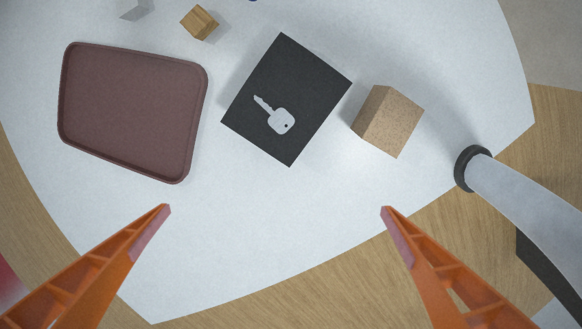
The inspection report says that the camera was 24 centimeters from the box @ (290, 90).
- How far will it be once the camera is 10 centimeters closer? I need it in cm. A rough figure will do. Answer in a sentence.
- That comes to 14 centimeters.
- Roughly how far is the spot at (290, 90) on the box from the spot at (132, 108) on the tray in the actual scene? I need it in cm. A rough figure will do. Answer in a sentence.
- Between the spot at (290, 90) on the box and the spot at (132, 108) on the tray, the distance is 23 centimeters.
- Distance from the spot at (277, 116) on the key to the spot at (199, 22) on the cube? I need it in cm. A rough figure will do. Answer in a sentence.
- The direct distance between the spot at (199, 22) on the cube and the spot at (277, 116) on the key works out to 14 centimeters.
